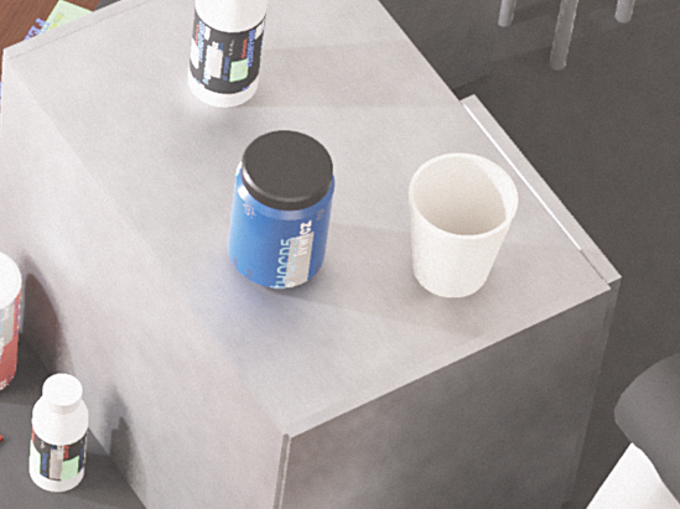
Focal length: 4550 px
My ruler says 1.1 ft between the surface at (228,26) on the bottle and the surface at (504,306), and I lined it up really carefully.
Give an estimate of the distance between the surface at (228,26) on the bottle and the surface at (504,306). 1.1 ft
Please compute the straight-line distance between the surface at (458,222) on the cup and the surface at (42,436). 1.5 ft
